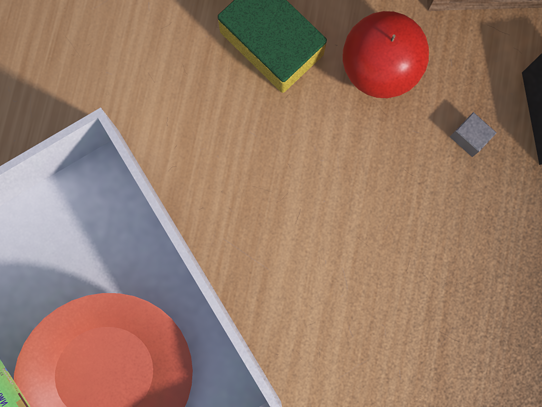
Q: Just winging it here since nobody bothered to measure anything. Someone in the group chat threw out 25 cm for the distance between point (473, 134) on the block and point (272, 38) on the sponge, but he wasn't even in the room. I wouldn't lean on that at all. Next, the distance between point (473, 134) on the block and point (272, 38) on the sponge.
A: 20.7 cm.
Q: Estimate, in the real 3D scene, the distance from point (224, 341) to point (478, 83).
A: 35 cm.
